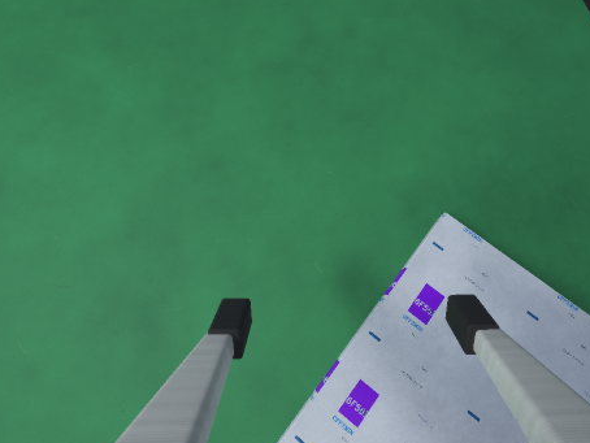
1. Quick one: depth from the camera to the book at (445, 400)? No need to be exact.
0.17 m
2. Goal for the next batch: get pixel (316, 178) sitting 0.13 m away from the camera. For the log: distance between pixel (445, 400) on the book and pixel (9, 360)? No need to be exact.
0.22 m
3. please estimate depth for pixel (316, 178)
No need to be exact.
0.22 m
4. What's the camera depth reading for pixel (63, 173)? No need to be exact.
0.23 m
